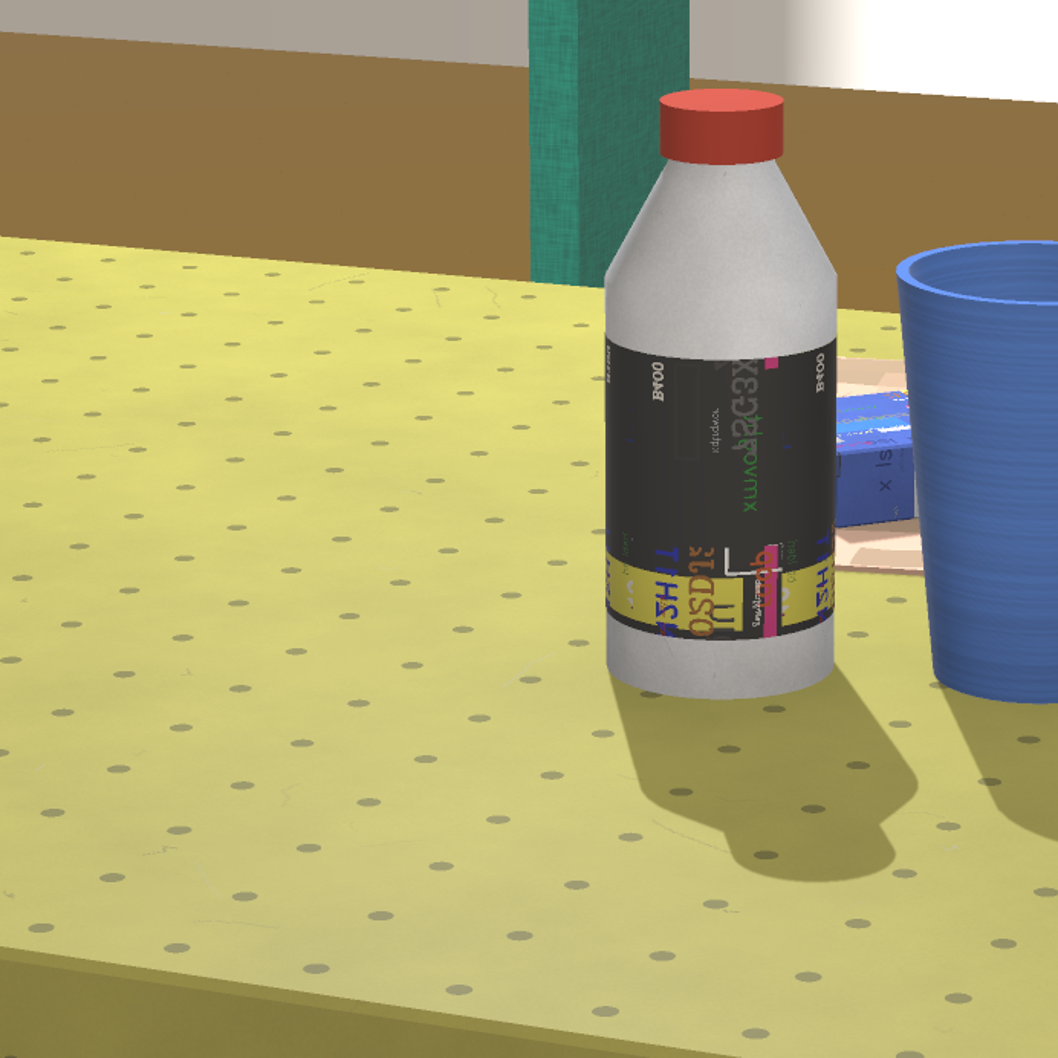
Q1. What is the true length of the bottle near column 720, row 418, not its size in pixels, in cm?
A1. 14.8 cm

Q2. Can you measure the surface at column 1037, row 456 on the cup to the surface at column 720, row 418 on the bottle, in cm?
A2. 7.6 cm

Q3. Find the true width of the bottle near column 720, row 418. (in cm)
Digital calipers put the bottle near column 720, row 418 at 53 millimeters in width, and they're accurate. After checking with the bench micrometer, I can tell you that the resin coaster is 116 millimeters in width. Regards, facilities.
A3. 5.3 cm

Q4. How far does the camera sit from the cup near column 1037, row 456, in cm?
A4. 100.1 cm

